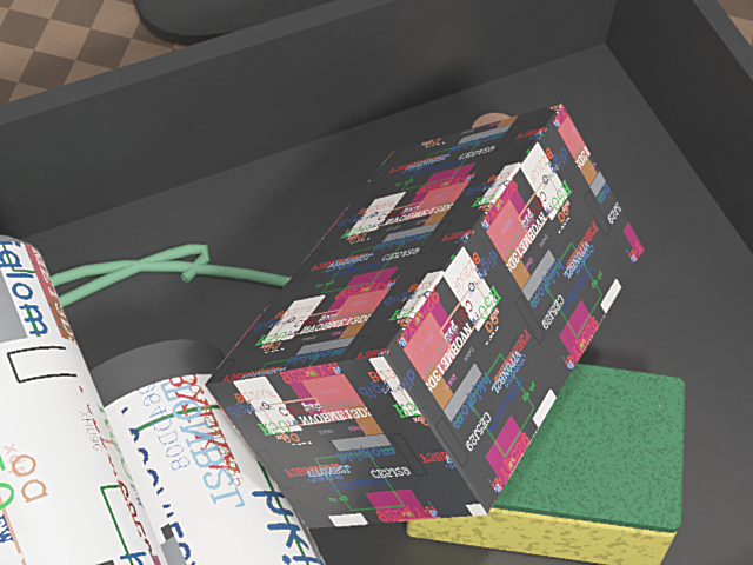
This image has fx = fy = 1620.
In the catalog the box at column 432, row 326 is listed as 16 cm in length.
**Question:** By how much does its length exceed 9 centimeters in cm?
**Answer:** 7 centimeters

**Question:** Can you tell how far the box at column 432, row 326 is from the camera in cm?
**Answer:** 49.1 centimeters

